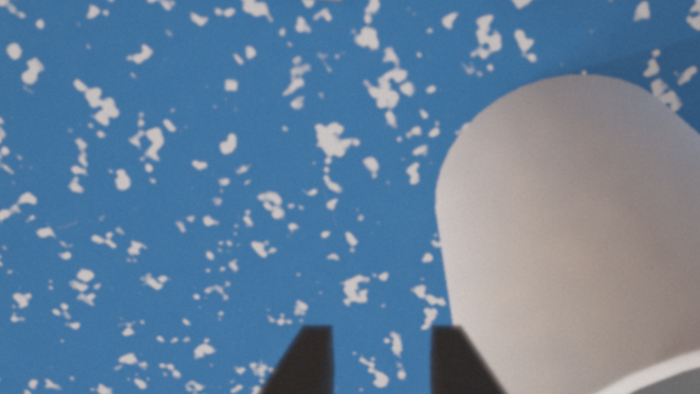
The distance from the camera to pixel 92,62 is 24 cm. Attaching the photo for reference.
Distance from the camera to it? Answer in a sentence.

The stated value is 24 cm.

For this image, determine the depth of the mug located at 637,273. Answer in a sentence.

The depth is 13.1 cm.

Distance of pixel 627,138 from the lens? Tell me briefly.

18 cm.

